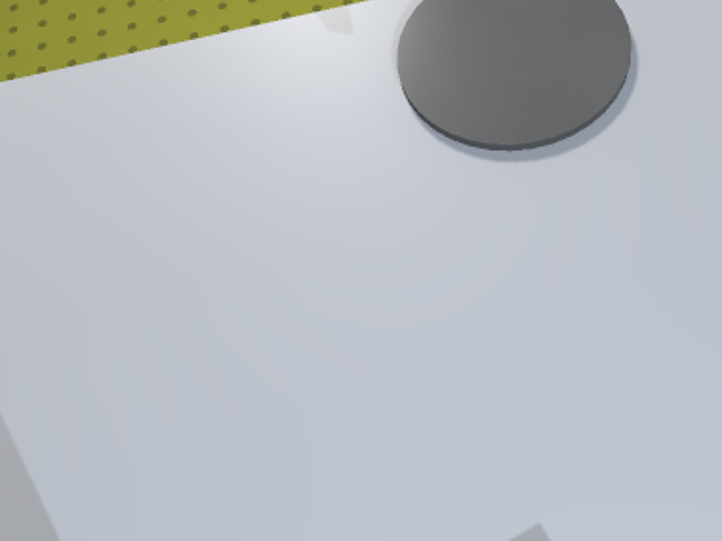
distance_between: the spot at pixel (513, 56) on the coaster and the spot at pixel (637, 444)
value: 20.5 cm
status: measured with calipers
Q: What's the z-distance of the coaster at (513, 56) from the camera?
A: 43.6 cm
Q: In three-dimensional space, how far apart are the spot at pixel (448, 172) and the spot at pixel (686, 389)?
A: 15.1 cm
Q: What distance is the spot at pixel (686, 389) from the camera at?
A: 34.4 cm
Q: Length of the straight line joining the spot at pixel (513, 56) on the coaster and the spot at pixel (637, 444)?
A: 20.5 cm
